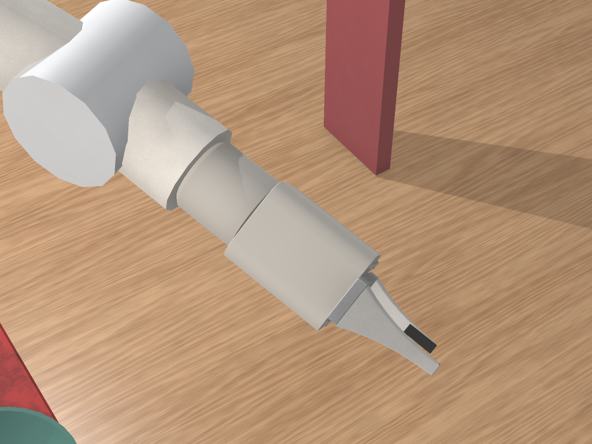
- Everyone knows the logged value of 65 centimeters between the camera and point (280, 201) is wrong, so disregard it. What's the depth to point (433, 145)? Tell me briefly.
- Somewhere near 208.3 centimeters.
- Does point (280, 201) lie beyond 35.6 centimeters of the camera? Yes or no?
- yes
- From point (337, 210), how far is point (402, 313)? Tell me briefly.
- Around 139.3 centimeters, point to point.
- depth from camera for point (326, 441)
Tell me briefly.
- Somewhere near 158.2 centimeters.
